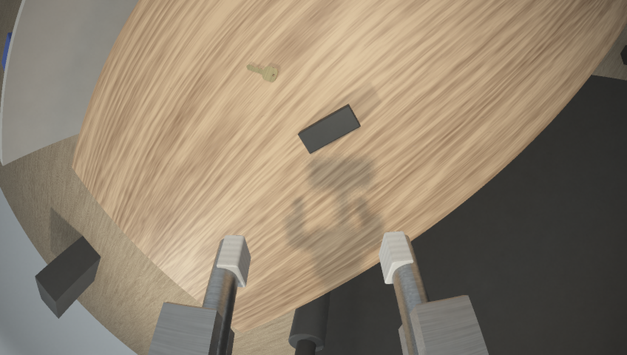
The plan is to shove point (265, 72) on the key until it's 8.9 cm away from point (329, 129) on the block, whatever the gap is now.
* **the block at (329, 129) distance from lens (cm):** 32.9
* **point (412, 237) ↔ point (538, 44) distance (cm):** 39.1
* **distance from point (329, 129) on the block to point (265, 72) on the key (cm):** 11.9
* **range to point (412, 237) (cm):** 40.1
